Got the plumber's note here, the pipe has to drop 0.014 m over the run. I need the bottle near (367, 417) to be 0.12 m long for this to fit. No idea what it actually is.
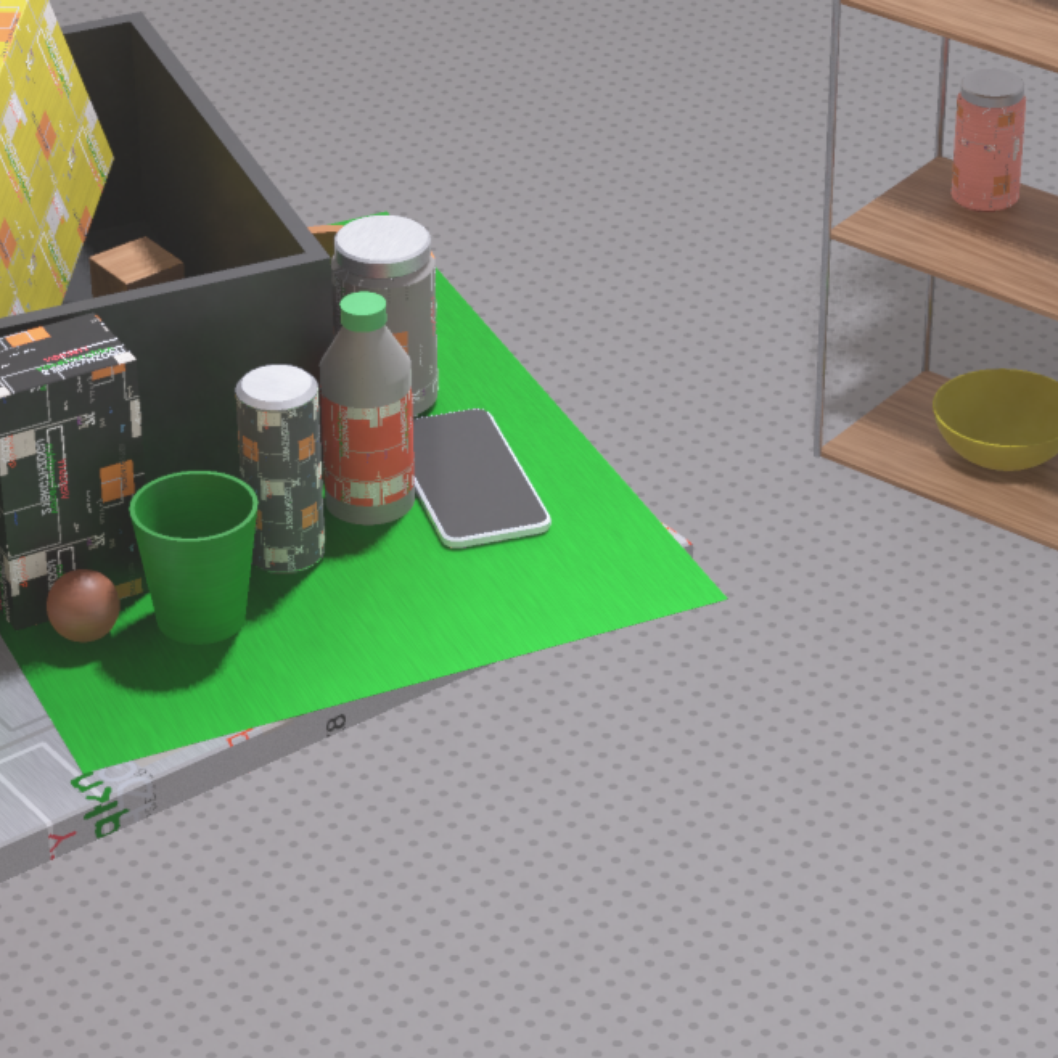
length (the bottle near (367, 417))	0.16 m.
